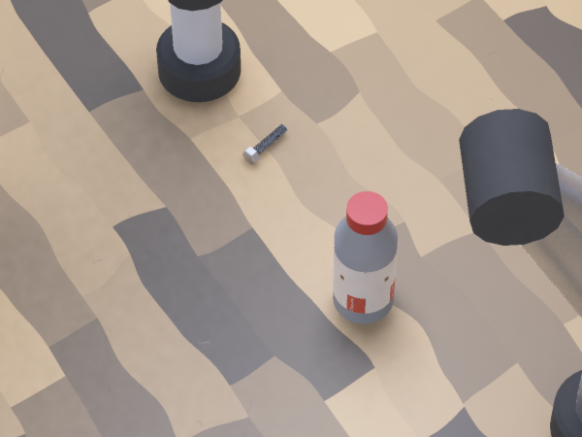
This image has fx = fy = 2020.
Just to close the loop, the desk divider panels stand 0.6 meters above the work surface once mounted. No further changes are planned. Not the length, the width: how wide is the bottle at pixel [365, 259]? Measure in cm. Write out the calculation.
Depth ~ 149.1 cm
Opposite edges: (333, 257), (395, 258)
Size in pixels = sqrt((395 - 333)**2 + (258 - 257)**2) = 62 px
True size = depth * size in pixels / focal length = 149.1 * 62 / 2020 = 4.6 cm
